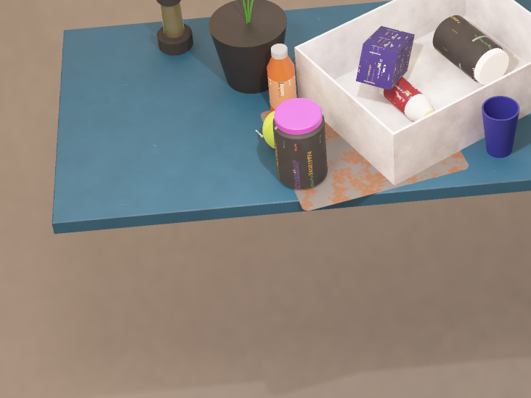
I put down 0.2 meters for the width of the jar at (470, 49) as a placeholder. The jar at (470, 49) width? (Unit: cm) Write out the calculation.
Depth ≈ 297.8 cm
Endpoints: (457, 67), (483, 33)
Apparent size = √((483 - 457)² + (67 - 33)²) = 43 px
Focal length ≈ 1610 px
Real size = depth × apparent size / focal length = 297.8 × 43 / 1610 = 8.0 cm
